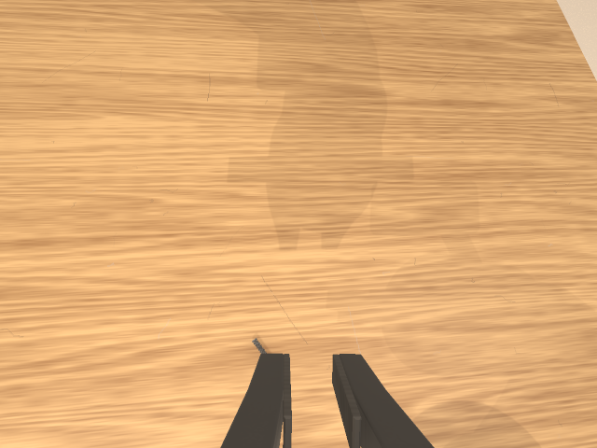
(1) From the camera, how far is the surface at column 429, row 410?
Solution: Measured from the camera, the surface at column 429, row 410 is 21.2 cm away.
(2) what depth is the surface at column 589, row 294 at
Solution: In camera coordinates, the surface at column 589, row 294 has a depth of 25.7 cm.
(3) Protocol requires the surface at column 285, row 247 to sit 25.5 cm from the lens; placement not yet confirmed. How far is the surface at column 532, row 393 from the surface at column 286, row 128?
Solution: The distance from the surface at column 532, row 393 to the surface at column 286, row 128 is 24.5 cm.
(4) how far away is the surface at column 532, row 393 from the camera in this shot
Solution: Measured from the camera, the surface at column 532, row 393 is 22.5 cm away.
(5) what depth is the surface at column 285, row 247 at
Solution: The surface at column 285, row 247 has a depth from the camera of 23.5 cm.
